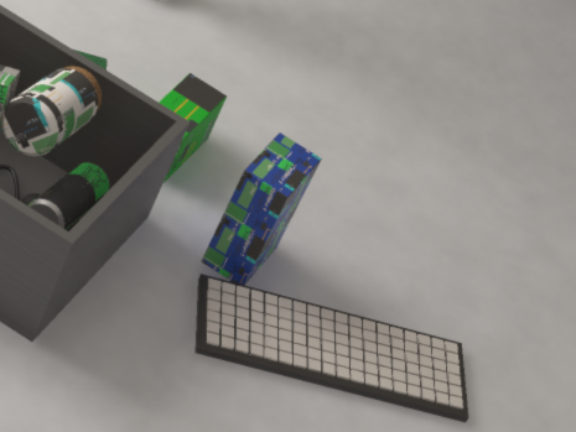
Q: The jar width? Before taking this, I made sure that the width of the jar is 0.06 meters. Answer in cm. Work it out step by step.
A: Real size = 6.0 cm (from the question)
Answer: 6.0 cm
